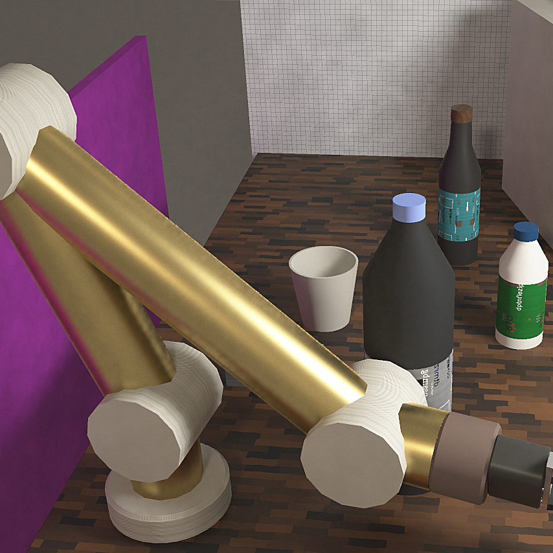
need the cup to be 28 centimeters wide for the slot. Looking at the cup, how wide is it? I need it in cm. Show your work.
Distance ≈ 125.1 cm
Opposite edges: (294, 289), (353, 289)
Apparent size = 353 - 294 = 59 px
Focal length ≈ 980 px
Real size = distance · apparent size / focal length = 125.1 · 59 / 980 = 7.5 cm
